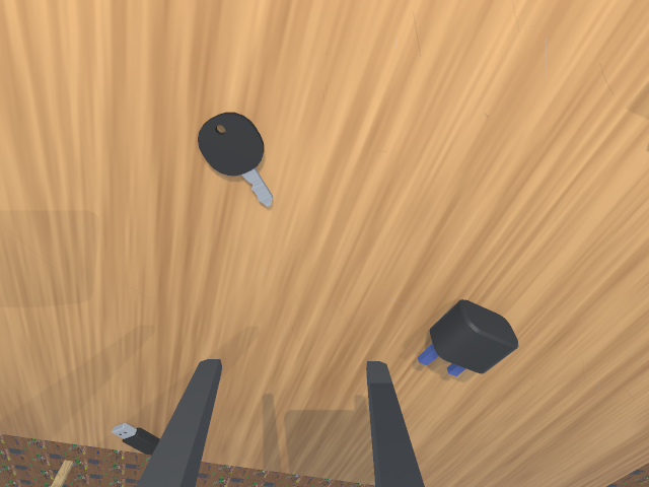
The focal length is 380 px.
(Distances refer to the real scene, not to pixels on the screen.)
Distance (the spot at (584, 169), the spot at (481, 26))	3 in.
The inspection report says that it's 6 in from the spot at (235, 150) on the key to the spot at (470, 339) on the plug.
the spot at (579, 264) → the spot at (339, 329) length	5 in.
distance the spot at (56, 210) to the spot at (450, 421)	12 in.
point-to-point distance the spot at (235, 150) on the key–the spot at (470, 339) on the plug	6 in.
